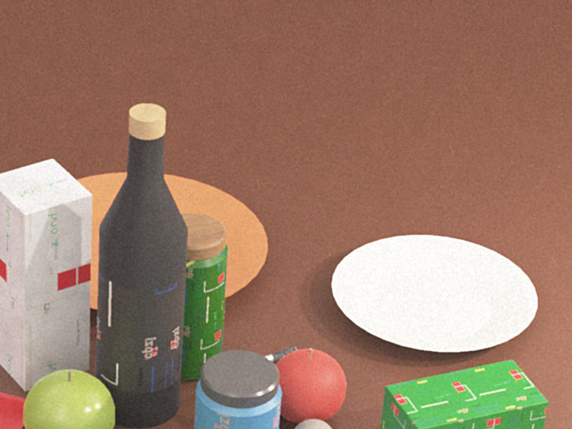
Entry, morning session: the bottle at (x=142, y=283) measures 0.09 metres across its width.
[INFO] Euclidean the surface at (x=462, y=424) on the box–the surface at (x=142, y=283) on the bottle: 0.35 metres
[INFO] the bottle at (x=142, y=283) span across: 0.09 metres
